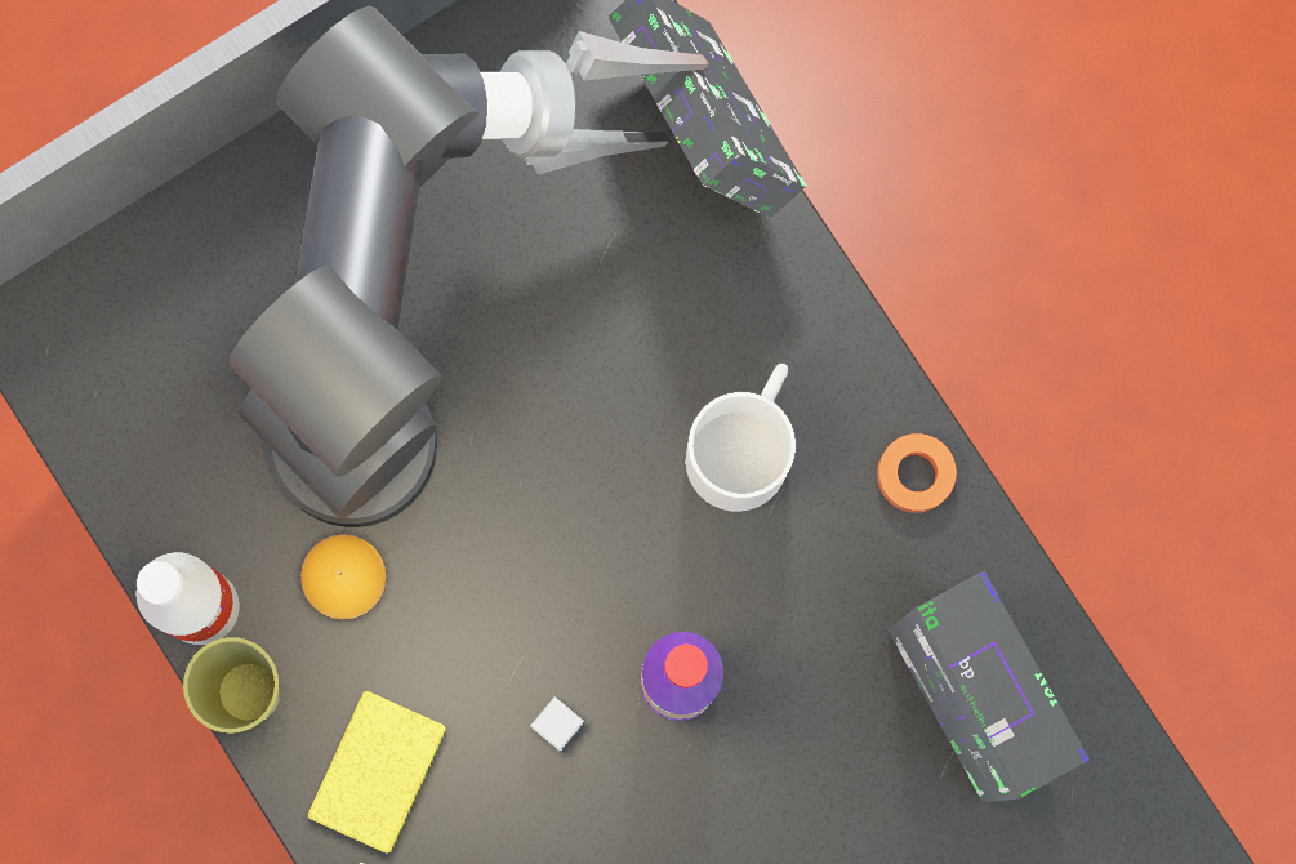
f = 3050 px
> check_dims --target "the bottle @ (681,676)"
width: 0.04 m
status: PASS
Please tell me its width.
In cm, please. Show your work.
Real span: about 4.0 cm, as given
There's nothing to calculate: the width is 4.0 cm.
